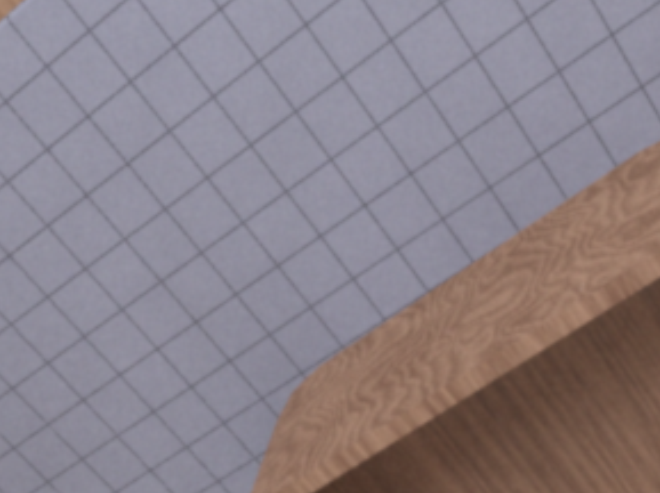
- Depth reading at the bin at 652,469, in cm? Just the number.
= 26.5
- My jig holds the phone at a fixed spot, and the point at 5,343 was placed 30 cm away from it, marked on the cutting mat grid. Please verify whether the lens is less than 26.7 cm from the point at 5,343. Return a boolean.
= false
